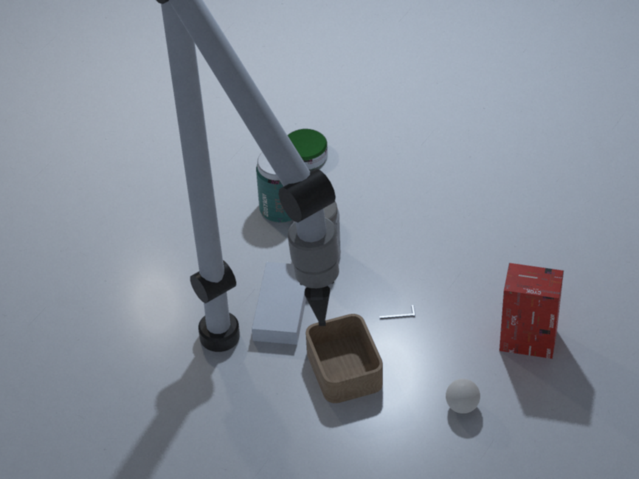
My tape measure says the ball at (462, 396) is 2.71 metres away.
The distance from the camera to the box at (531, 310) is 2.74 metres.
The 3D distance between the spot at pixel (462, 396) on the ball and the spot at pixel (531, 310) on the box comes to 0.18 metres.
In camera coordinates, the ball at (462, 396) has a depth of 2.71 metres.
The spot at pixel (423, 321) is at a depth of 2.89 metres.
